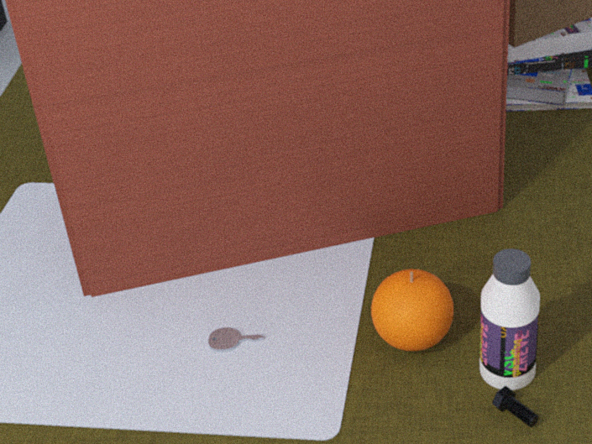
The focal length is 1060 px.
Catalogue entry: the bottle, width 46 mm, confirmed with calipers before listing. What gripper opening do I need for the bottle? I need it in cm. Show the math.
Physical size = 4.6 cm (from the question)
So the width is 4.6 cm.
